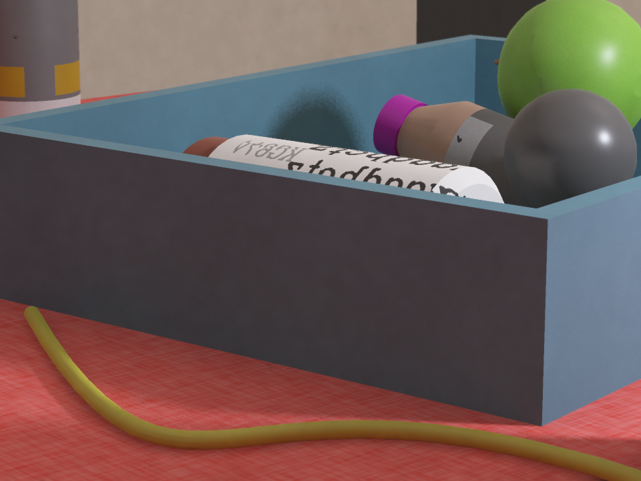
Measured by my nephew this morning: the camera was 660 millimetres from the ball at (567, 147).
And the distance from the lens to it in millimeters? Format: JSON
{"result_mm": 660}
